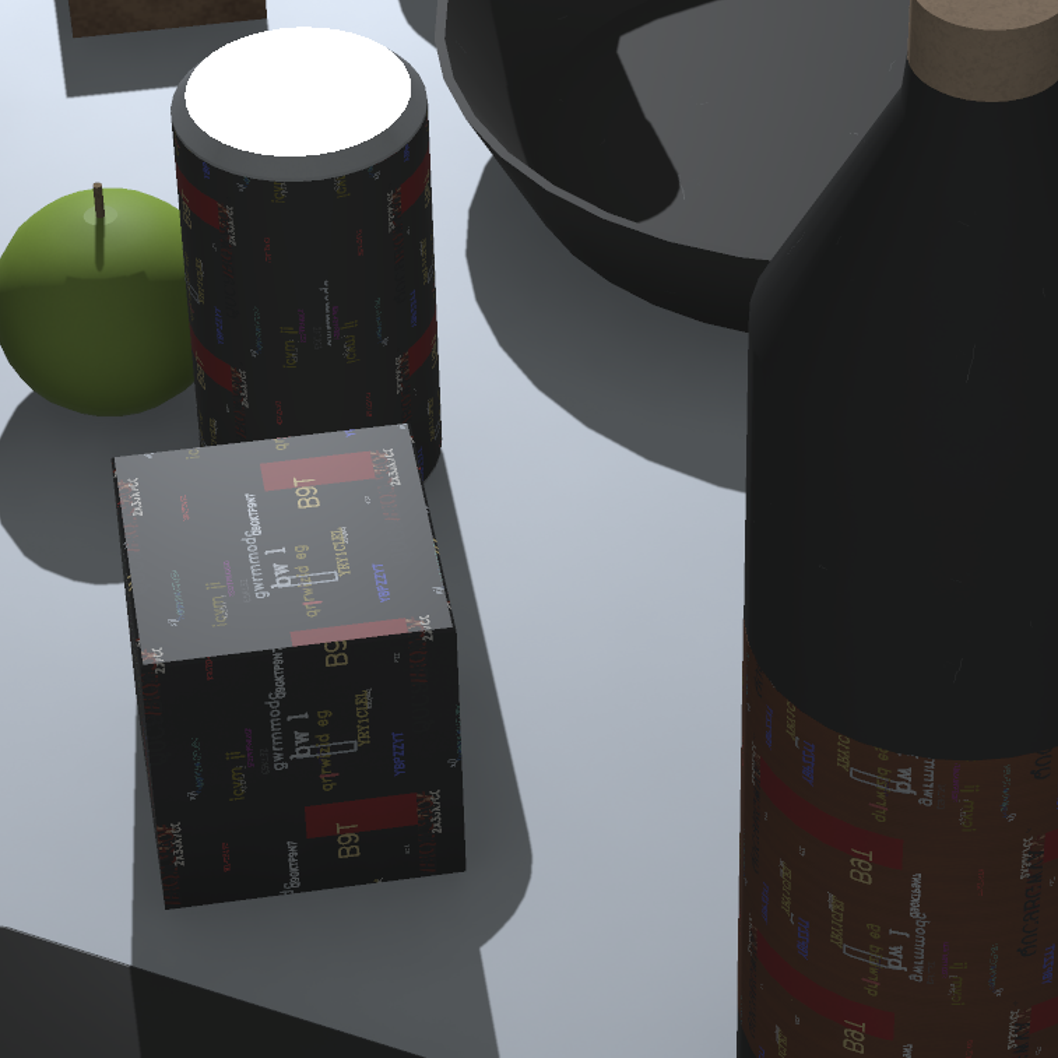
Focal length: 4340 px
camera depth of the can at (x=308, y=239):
43 inches
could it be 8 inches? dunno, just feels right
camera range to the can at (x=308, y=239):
43 inches
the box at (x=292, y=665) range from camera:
40 inches
